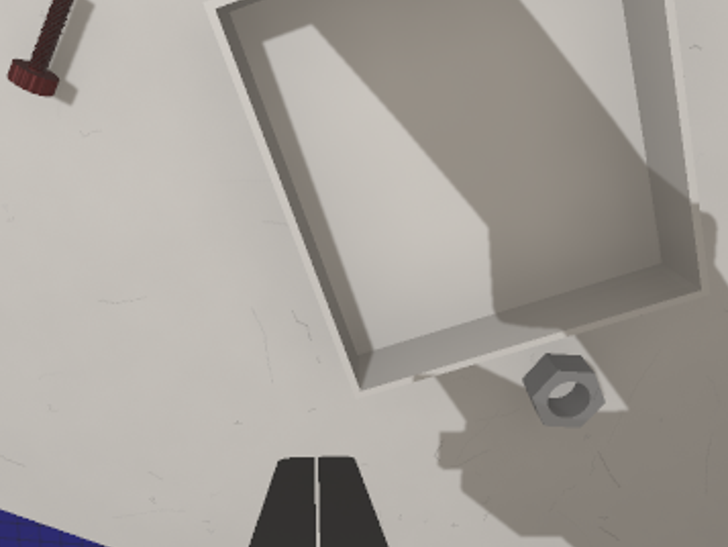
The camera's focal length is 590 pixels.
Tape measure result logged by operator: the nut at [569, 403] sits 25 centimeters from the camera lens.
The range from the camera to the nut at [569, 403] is 25 centimeters.
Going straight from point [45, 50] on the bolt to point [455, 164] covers 14 centimeters.
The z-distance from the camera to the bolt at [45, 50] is 18 centimeters.
